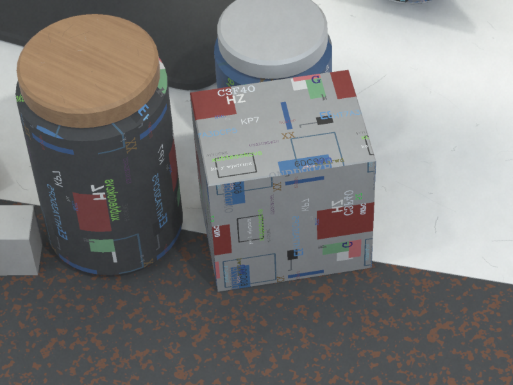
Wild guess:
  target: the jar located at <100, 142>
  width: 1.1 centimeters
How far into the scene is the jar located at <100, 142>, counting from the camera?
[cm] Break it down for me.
Physical size: about 8.4 cm
Opposite edges: (30, 160), (173, 128)
Apparent size = sqrt((173 - 30)^2 + (160 - 128)^2) = 147 px
Focal length: about 1450 px
Depth = focal length * physical size / apparent size = 1450 * 8.4 / 147 = 82.9 cm
